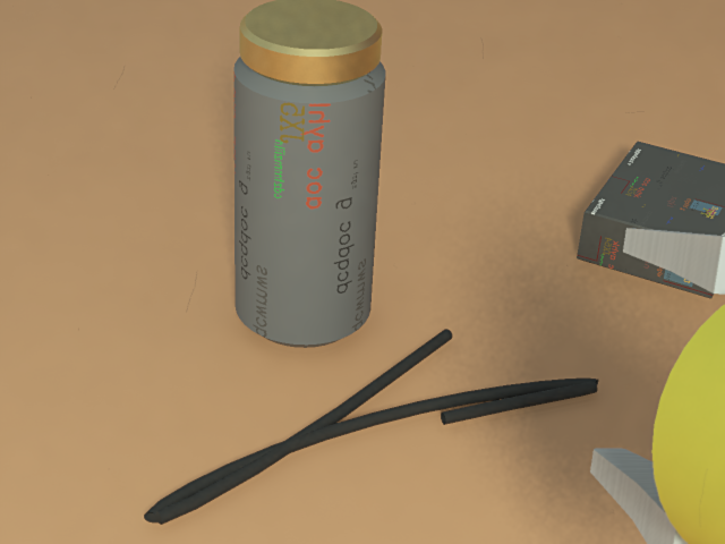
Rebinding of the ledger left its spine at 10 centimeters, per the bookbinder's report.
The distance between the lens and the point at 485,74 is 81 centimeters.
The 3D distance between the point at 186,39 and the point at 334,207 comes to 35 centimeters.
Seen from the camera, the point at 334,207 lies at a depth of 52 centimeters.
